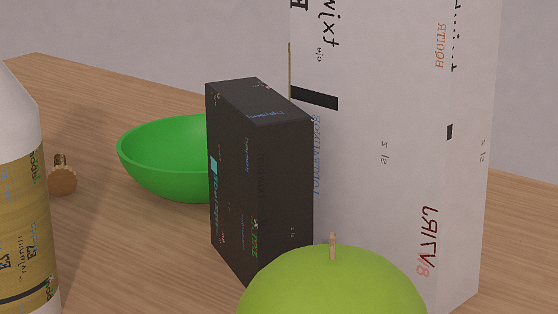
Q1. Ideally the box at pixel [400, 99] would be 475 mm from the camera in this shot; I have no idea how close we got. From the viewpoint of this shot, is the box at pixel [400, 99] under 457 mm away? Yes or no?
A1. Yes.

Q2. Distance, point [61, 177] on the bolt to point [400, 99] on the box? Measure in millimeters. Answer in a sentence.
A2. Measured in 3D, the distance from point [61, 177] on the bolt to point [400, 99] on the box is 247 mm.

